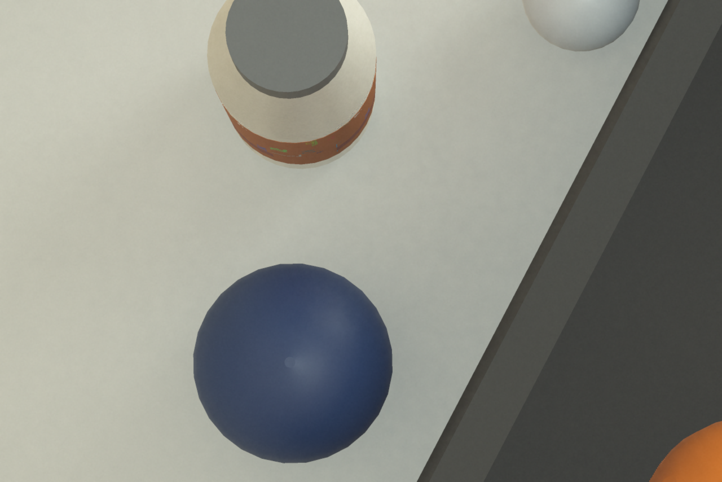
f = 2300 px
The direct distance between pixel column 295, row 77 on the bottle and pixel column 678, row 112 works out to 164 millimetres.
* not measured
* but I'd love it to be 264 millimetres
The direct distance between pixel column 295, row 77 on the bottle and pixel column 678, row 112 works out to 164 millimetres.
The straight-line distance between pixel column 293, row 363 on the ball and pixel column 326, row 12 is 109 millimetres.
